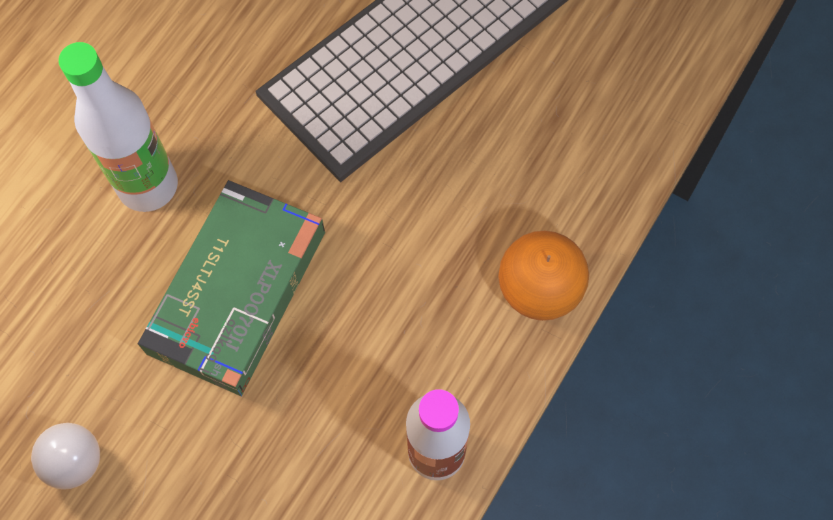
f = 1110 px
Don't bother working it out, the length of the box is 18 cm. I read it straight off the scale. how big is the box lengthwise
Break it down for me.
Real span = 18.0 cm (as stated)
So the length is 18.0 cm.
